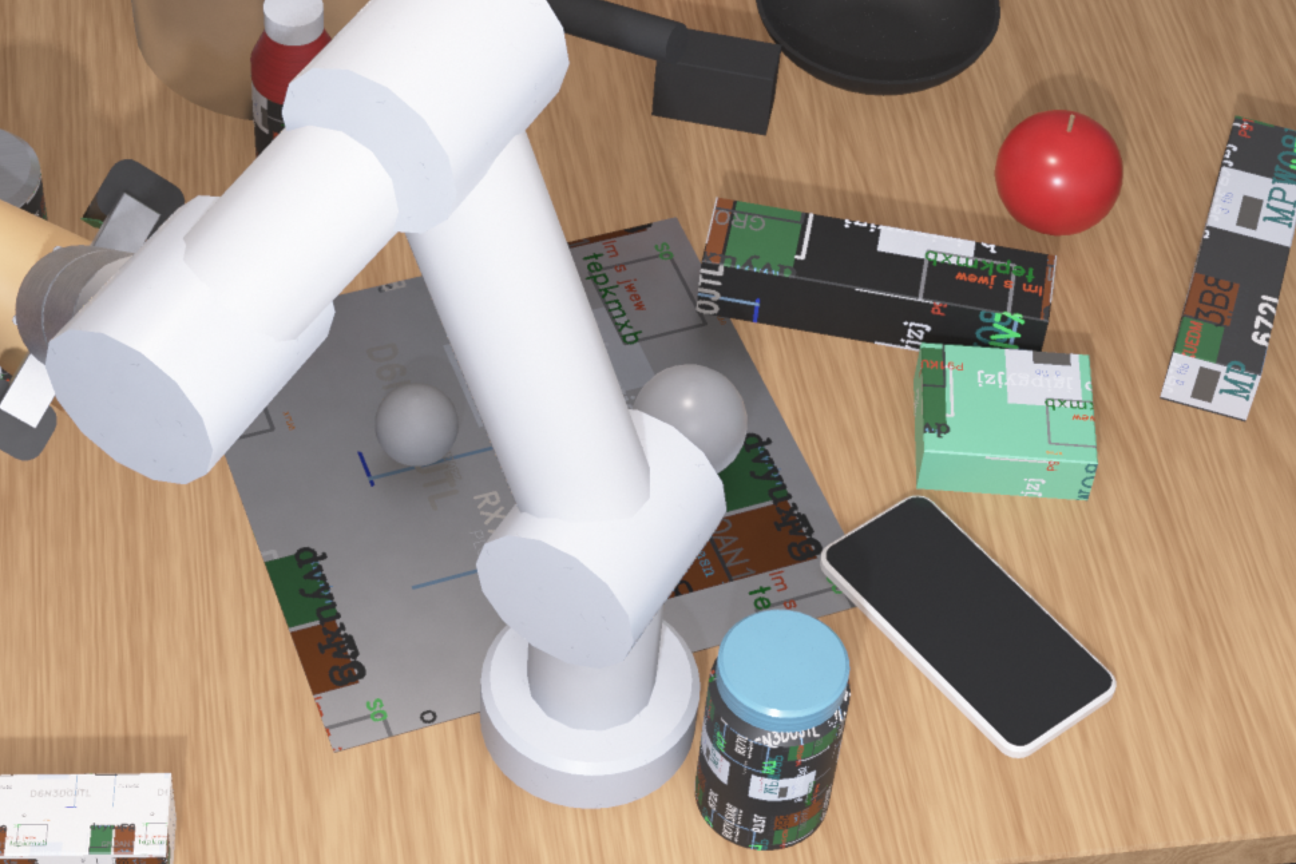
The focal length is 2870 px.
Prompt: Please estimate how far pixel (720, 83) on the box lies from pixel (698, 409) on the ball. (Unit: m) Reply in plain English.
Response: Straight line: 0.25 metres.

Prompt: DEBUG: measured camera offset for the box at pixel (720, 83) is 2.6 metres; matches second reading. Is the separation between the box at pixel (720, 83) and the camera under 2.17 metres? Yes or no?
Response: no

